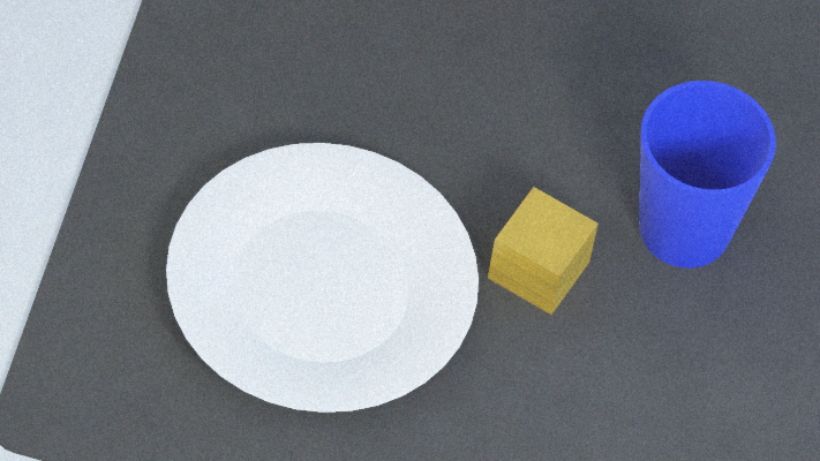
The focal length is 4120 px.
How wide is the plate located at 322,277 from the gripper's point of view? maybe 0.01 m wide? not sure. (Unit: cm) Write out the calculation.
Depth ~ 228.2 cm
Opposite edges: (167, 277), (478, 277)
Size in pixels = 478 - 167 = 311 px
Physical size = depth * size in pixels / focal length = 228.2 * 311 / 4120 = 17.2 cm
